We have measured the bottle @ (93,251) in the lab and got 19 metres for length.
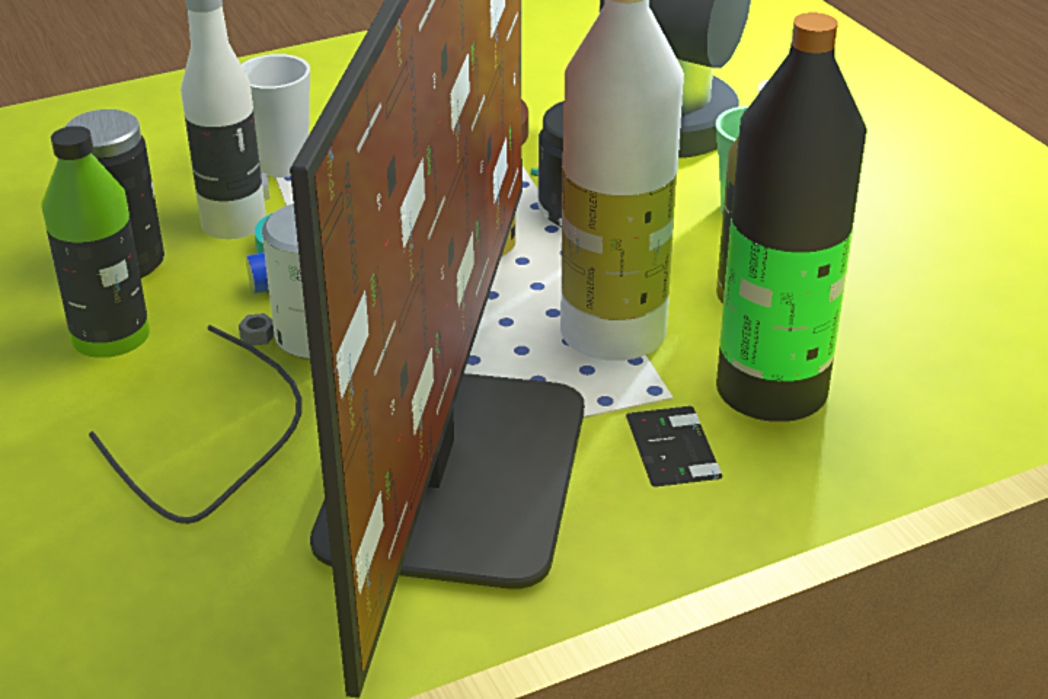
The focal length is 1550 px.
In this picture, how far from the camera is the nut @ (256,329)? ~1.27 metres.
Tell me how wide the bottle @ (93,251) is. ~0.06 metres.
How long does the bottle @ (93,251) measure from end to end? It looks closer to 0.19 metres, so I'd double-check that 19 metres.
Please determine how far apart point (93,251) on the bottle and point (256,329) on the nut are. ~0.15 metres.
